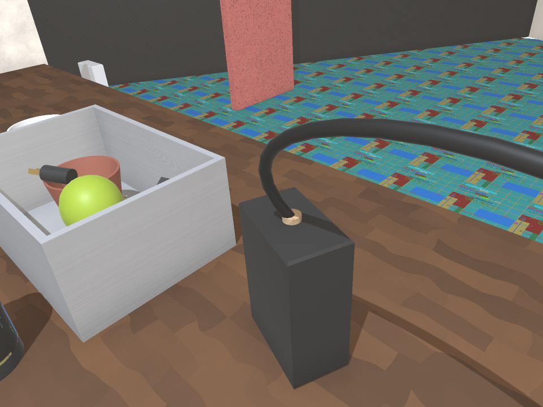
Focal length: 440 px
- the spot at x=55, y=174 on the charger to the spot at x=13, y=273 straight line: 12.9cm
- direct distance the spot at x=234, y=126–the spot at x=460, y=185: 128.7cm
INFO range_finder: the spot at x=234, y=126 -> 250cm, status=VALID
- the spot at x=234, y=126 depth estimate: 250cm
